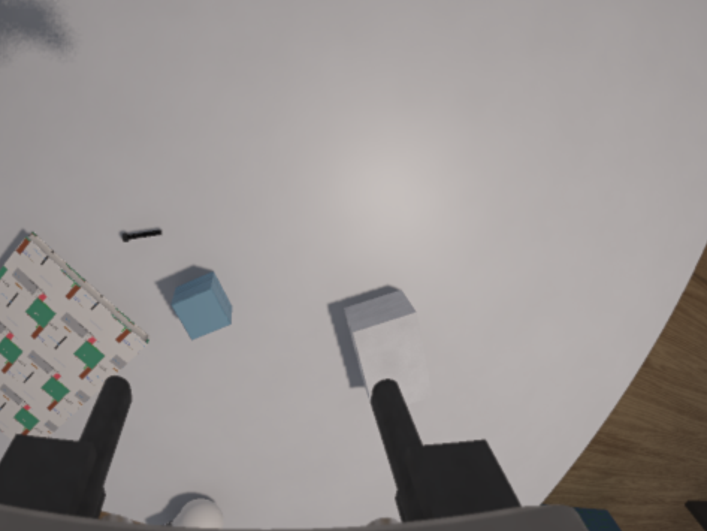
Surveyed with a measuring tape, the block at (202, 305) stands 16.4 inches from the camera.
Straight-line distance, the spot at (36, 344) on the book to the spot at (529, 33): 22.1 inches.
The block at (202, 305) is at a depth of 16.4 inches.
